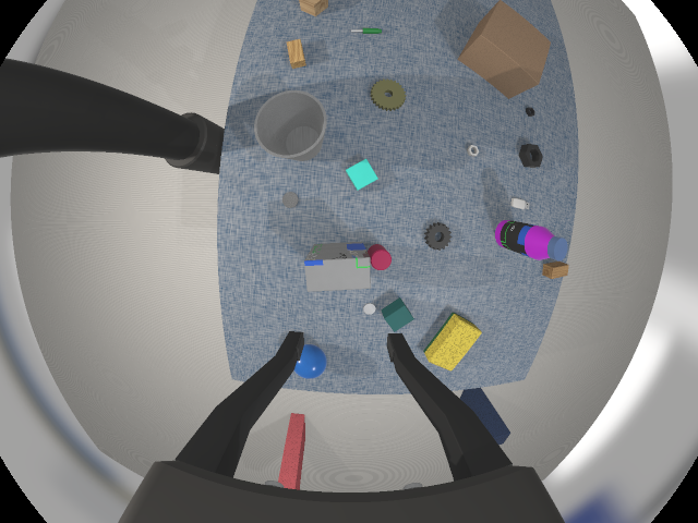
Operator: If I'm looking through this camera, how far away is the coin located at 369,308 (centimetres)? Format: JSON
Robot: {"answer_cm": 37.9}
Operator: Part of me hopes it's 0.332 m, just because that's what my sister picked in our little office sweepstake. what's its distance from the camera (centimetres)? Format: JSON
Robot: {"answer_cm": 37.9}
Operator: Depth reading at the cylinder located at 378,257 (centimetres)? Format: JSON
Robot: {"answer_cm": 31.8}
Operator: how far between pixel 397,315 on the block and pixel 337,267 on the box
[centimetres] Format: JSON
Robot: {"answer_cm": 14.3}
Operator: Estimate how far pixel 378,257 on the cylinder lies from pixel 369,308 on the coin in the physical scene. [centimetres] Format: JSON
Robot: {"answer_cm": 9.9}
